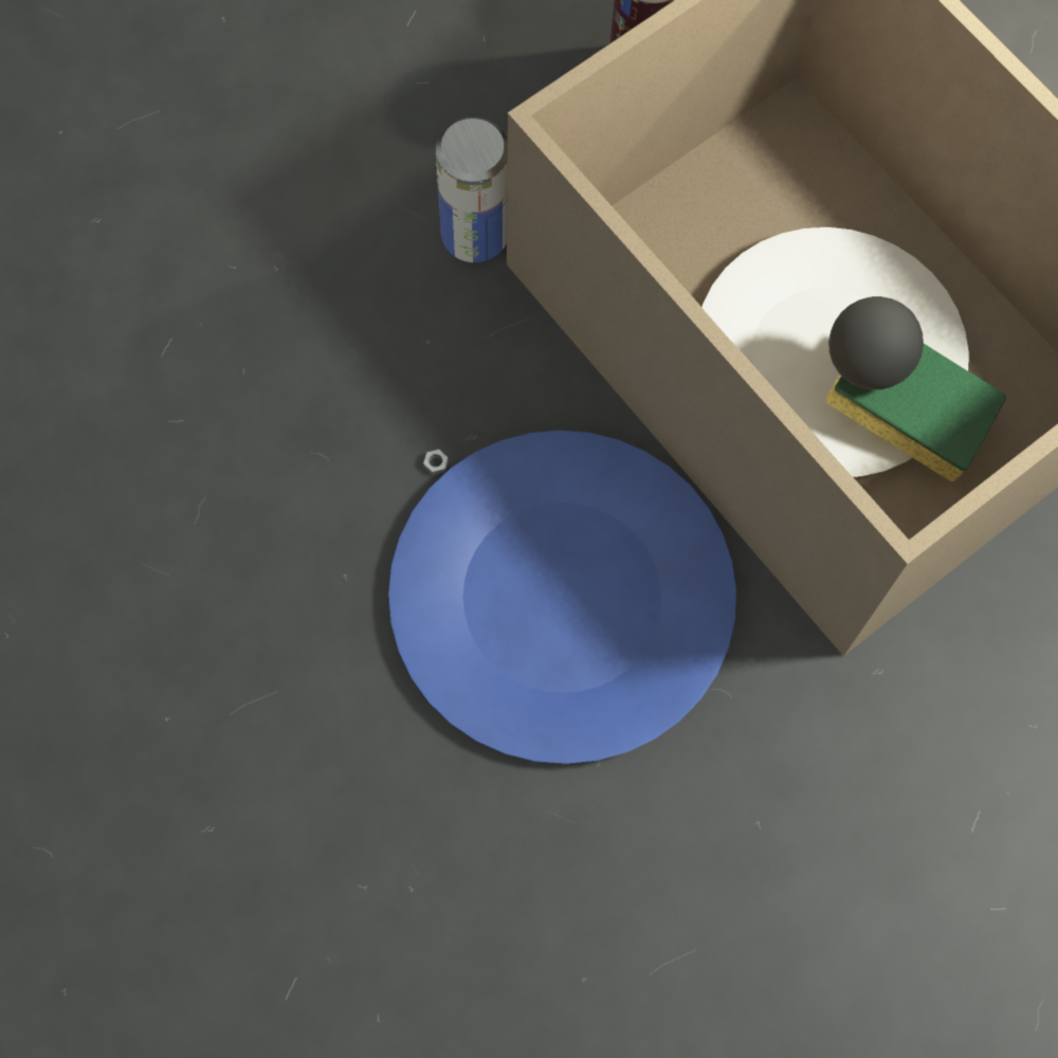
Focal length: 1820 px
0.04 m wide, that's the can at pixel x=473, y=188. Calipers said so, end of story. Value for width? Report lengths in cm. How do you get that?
Physical span = 4.0 cm (as stated)
No estimate is needed, so the answer is 4.0 cm.
